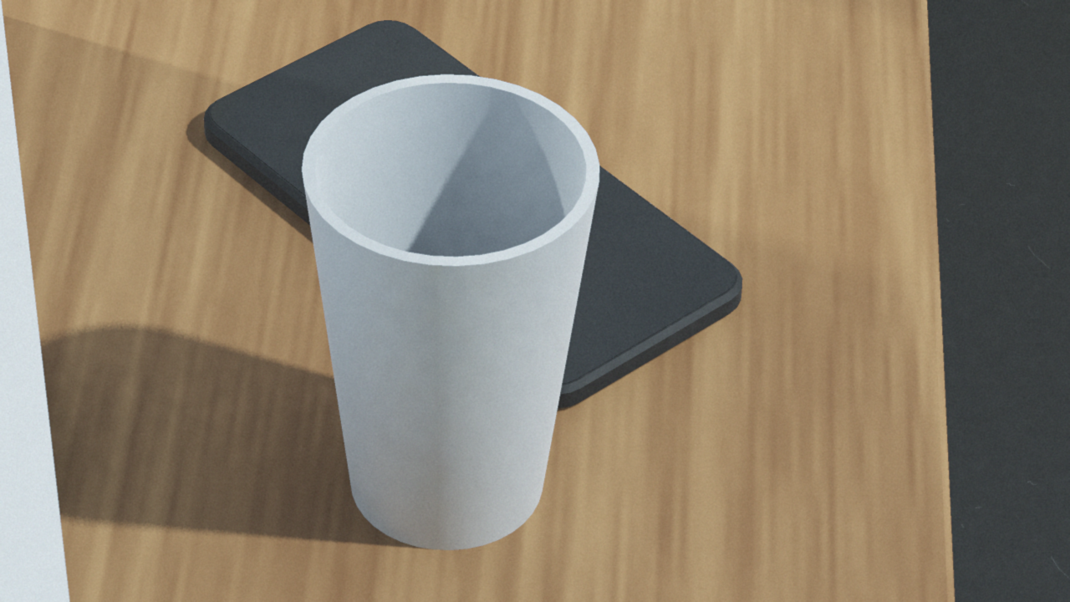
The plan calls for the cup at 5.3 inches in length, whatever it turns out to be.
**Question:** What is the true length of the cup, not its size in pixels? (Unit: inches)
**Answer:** 4.6 inches

